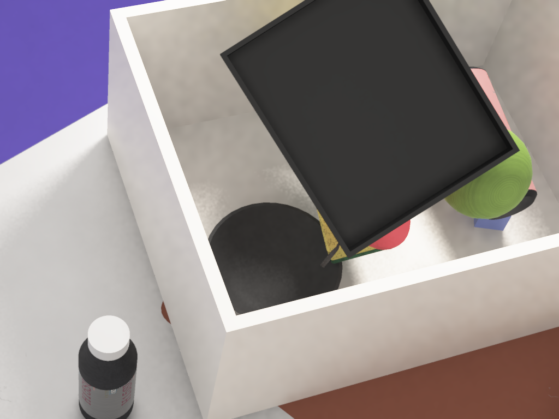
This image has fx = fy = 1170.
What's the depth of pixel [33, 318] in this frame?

Depth: 975 millimeters.

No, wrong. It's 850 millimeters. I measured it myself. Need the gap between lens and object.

The answer is 850 millimeters.

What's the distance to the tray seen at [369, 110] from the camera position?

The camera is 792 millimeters from the tray seen at [369, 110].

